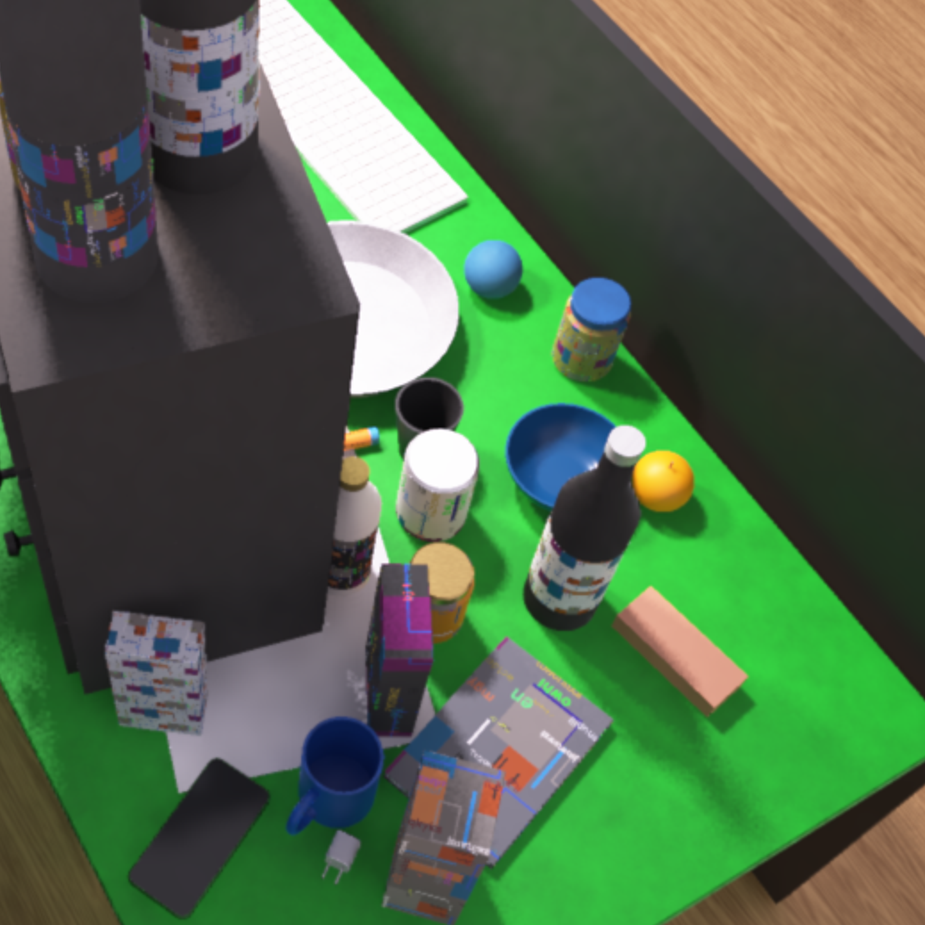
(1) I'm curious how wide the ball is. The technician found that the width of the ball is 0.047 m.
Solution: 0.047 m.
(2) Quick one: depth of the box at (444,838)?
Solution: 0.83 m.
